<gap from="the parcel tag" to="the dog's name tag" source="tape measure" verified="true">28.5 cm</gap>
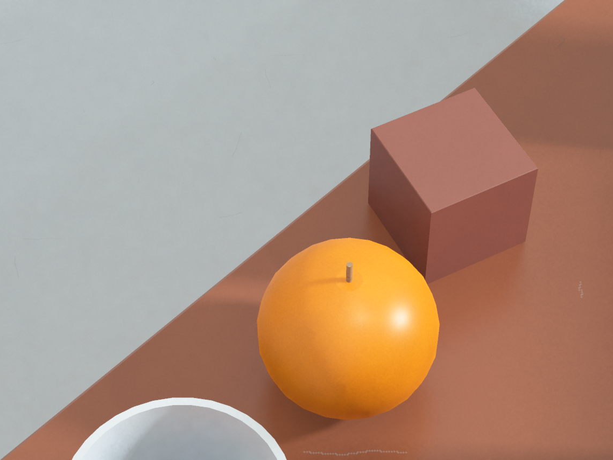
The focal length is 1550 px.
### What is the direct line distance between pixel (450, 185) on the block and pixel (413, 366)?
about 8.6 cm

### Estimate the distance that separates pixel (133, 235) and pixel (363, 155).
about 26.1 cm

